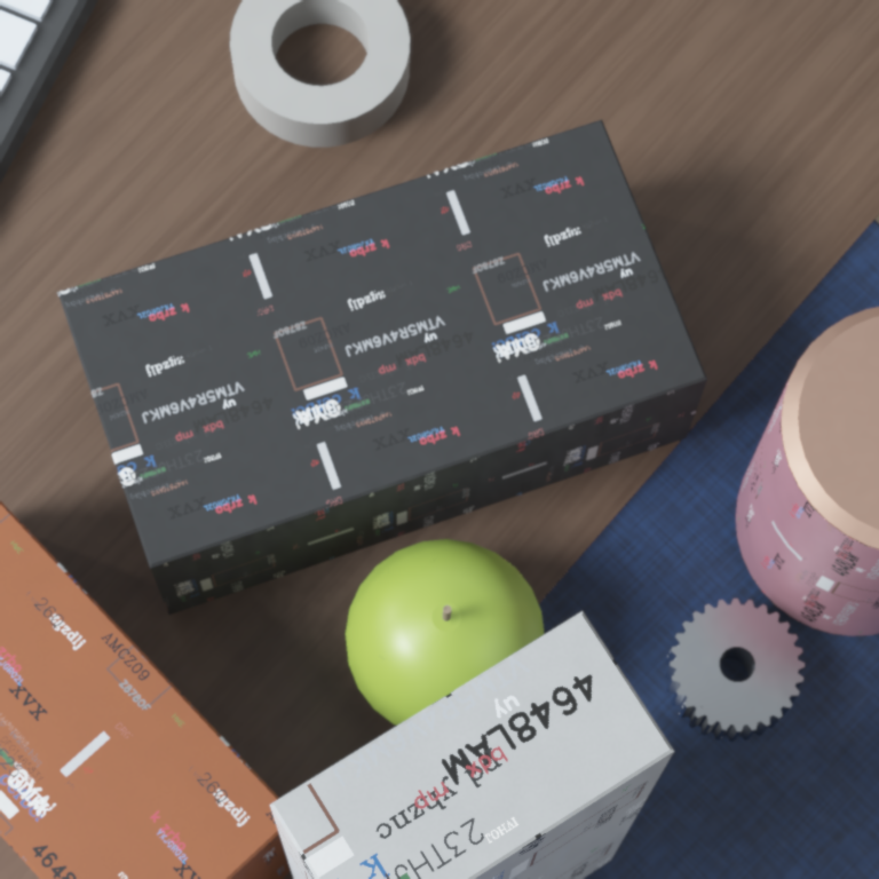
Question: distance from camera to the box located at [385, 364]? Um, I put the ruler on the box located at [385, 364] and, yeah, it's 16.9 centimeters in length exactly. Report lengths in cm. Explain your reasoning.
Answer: Physical size ≈ 16.9 cm (given)
Opposite edges: (112, 453), (662, 267)
Size in pixels = sqrt((662 - 112)^2 + (453 - 267)^2) = 581 px
Focal length ≈ 2510 px
Depth = focal length * physical size / size in pixels = 2510 * 16.9 / 581 = 73.0 cm
